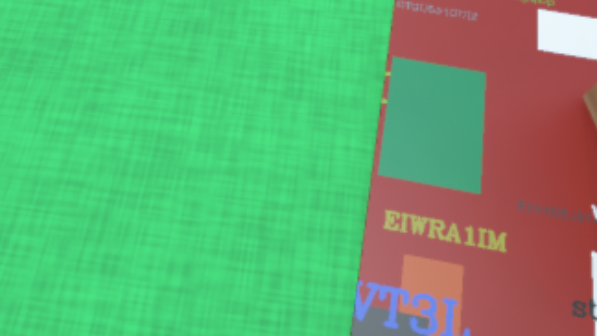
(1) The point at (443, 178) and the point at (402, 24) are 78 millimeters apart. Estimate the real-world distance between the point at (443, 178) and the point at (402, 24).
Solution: 78 millimeters.
